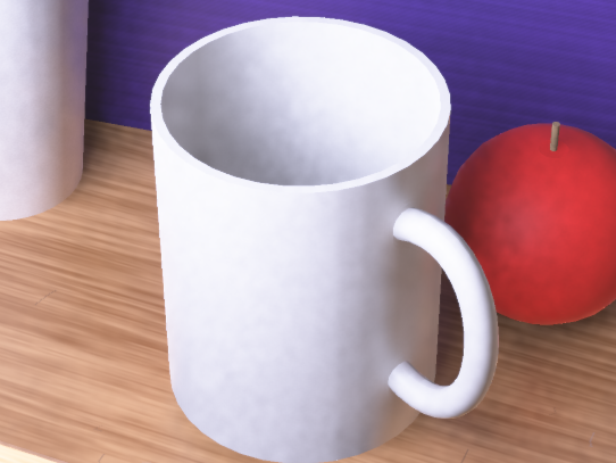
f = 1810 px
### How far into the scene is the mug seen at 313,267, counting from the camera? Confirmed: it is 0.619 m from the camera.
0.619 m

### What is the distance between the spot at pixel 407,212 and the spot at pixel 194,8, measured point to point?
0.211 m

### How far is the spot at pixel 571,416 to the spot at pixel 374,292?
0.113 m

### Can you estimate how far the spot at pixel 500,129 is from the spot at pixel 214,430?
0.194 m

